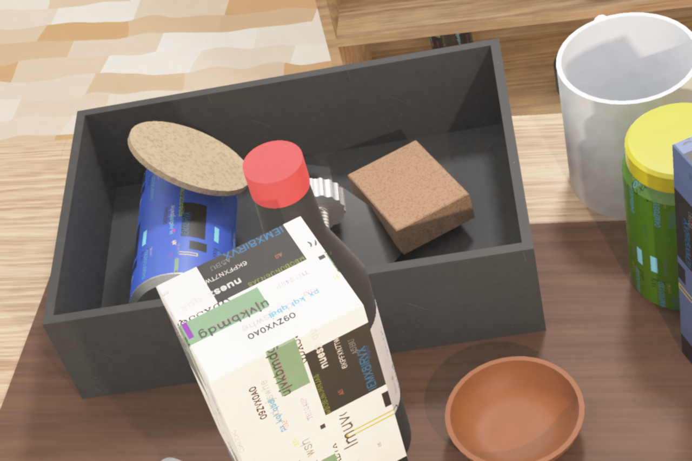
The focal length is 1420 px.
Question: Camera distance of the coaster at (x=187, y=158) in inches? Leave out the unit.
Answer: 36.9

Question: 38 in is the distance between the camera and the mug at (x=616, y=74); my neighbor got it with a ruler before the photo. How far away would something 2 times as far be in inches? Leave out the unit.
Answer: 76

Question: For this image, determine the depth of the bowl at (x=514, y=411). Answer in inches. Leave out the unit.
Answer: 33.3

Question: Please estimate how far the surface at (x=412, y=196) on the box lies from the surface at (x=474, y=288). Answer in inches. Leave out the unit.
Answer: 4.2

